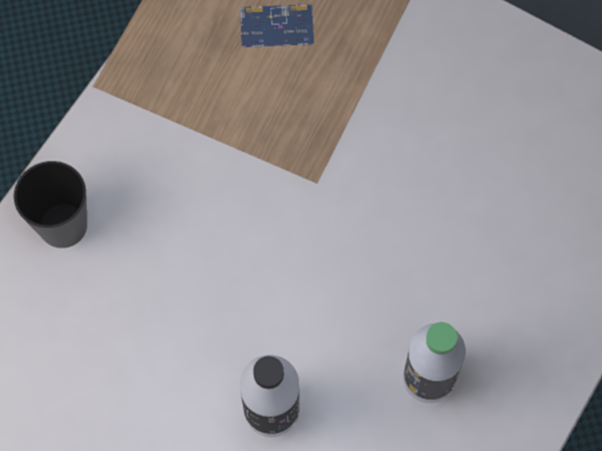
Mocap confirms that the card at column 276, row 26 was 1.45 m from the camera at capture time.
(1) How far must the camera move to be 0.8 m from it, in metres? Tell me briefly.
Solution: That would be 0.65 m.
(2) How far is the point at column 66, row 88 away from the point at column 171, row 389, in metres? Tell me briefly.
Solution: It comes to 0.9 m.
